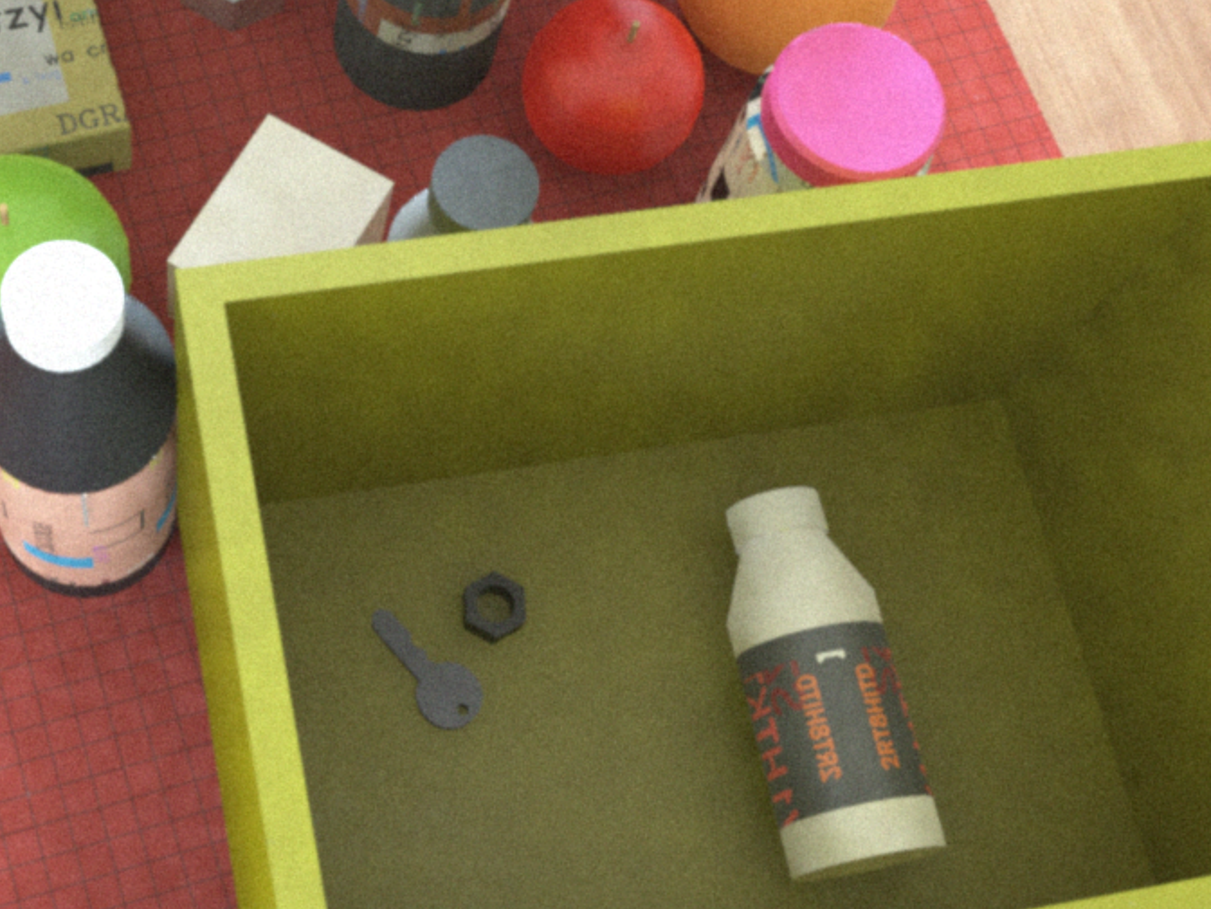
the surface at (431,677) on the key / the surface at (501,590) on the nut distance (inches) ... 1.4
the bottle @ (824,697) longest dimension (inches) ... 4.7
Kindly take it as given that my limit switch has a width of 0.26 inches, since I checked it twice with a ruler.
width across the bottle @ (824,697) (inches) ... 1.8
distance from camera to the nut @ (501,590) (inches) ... 25.5
